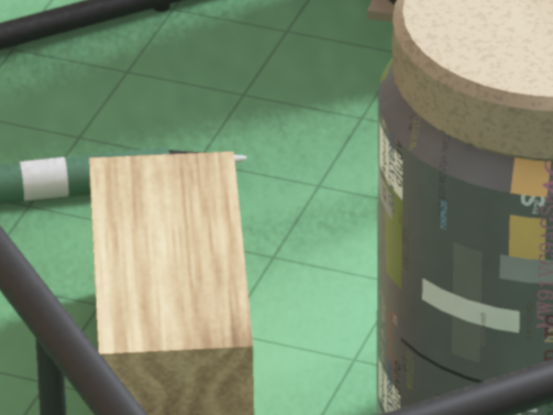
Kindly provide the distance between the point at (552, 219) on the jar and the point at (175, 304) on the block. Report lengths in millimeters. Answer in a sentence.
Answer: The segment joining the point at (552, 219) on the jar and the point at (175, 304) on the block has a length of 100 mm.
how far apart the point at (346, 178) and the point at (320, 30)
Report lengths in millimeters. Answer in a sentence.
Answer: Measured in 3D, the distance from the point at (346, 178) to the point at (320, 30) is 65 mm.
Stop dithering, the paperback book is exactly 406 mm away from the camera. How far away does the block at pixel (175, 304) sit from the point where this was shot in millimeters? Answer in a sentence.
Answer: The range from the camera to the block at pixel (175, 304) is 840 mm.
